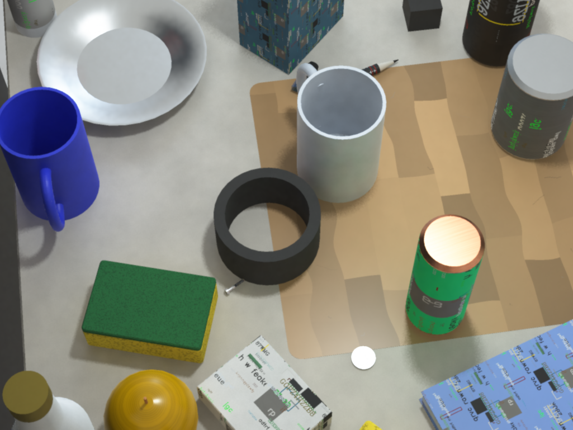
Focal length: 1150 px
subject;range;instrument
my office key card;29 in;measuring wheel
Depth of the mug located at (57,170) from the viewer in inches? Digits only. 40
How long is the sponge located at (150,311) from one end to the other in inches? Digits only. 4
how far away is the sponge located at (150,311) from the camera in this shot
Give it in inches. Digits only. 39
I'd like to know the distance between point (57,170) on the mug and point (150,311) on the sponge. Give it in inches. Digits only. 6
